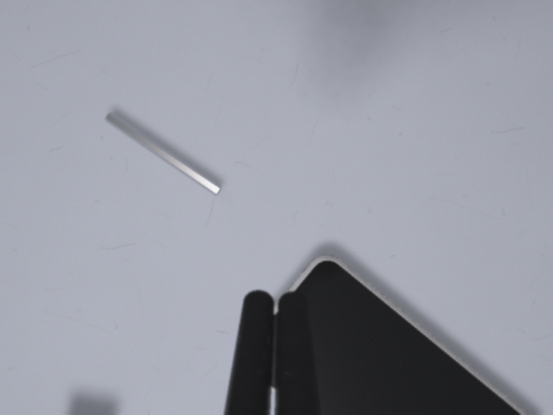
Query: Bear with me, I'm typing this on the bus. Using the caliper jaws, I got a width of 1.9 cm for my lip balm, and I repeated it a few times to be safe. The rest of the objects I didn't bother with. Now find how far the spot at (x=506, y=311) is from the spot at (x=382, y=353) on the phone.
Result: About 6.9 cm.
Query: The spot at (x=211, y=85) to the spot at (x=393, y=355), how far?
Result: About 16.4 cm.
